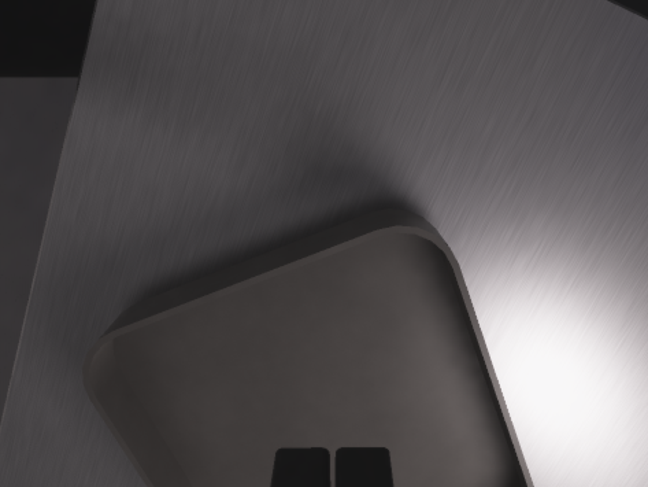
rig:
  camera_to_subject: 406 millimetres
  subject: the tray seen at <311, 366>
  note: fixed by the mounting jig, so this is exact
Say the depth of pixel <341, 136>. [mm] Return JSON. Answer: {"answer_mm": 351}
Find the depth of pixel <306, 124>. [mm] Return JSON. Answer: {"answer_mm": 349}
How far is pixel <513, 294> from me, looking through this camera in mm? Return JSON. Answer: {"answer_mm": 389}
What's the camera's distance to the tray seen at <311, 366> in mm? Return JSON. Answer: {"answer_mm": 406}
